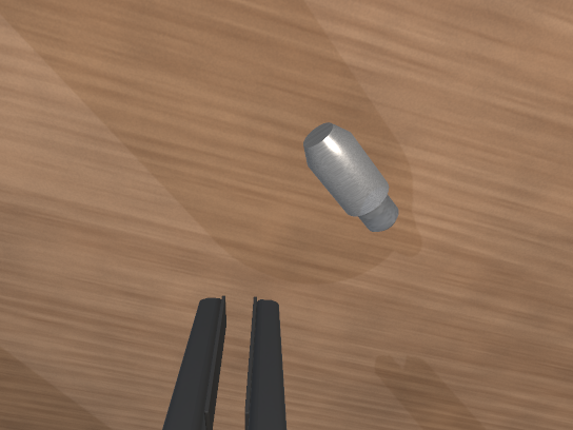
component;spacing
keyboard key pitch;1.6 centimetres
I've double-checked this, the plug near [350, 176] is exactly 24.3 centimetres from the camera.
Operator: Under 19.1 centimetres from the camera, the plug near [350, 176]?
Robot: No.
